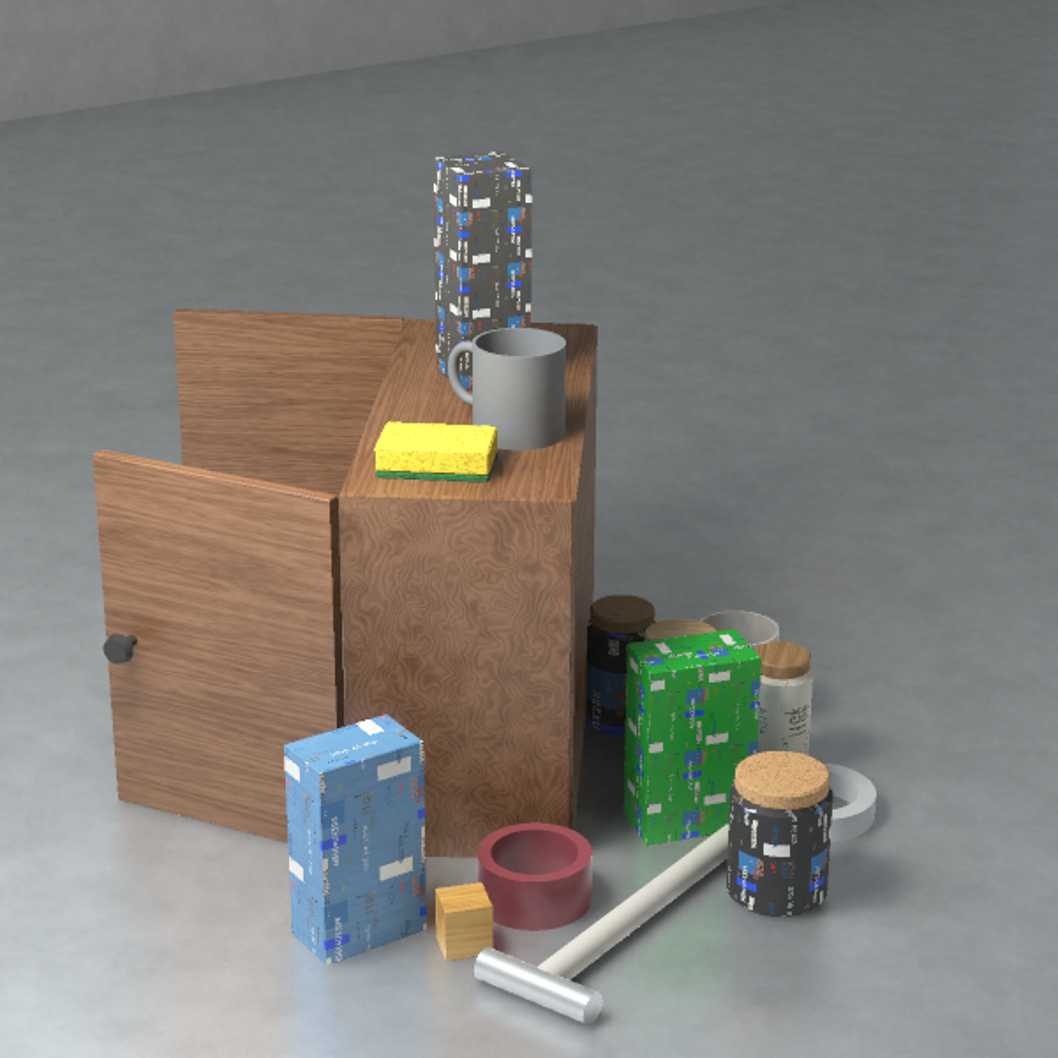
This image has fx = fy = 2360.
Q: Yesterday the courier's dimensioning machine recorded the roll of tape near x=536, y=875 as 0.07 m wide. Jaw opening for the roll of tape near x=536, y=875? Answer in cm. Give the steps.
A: Physical size = 7.0 cm (given)
Answer: 7.0 cm
